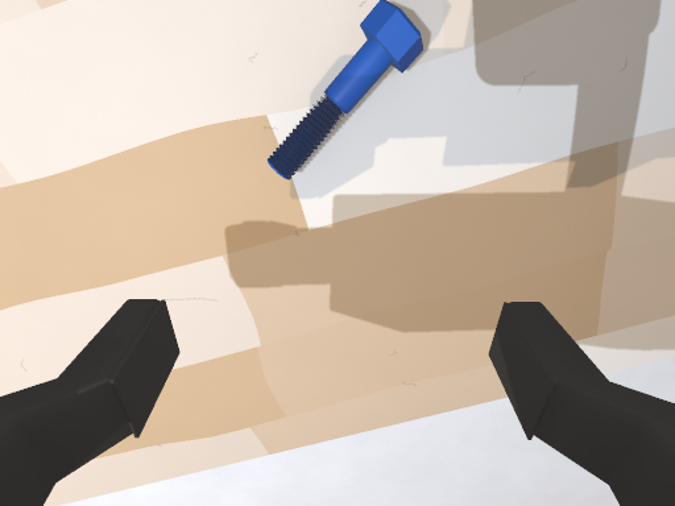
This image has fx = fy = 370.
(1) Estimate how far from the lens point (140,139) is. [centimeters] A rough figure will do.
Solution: Point (140,139) sits 12 centimeters from the camera.
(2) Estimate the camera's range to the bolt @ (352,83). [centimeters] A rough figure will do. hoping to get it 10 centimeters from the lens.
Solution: The camera depth at the bolt @ (352,83) is 11 centimeters.
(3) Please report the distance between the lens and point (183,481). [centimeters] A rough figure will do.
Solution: The distance from the camera to point (183,481) is 20 centimeters.
